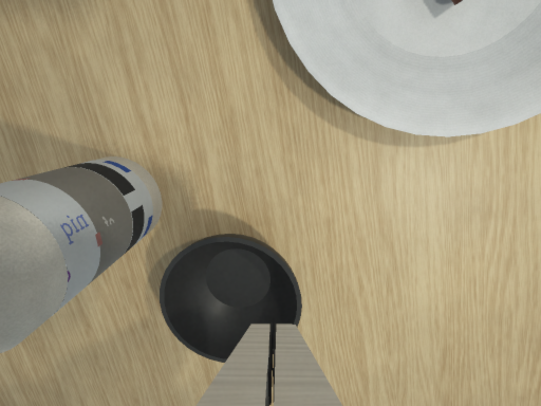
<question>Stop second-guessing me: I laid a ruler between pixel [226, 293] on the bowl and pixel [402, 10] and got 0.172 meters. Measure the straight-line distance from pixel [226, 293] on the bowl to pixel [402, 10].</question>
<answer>0.172 meters</answer>
